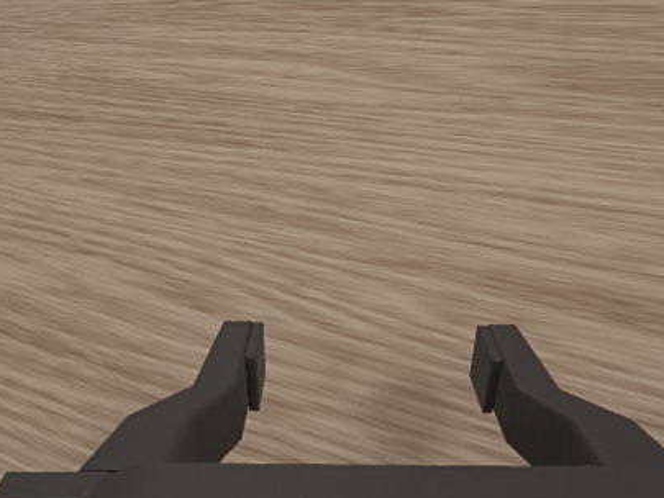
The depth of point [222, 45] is 11.7 inches.
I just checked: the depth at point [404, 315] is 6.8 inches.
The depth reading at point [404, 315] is 6.8 inches.
